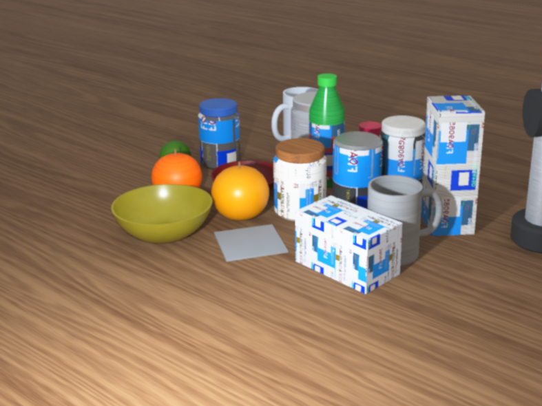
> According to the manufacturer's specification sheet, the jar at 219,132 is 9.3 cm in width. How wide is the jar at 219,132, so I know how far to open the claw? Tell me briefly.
9.3 cm
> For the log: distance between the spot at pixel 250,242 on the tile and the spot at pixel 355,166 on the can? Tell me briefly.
26.8 cm
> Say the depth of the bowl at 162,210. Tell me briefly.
Depth: 165.2 cm.
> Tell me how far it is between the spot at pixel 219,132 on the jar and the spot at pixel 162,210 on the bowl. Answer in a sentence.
It comes to 28.7 cm.
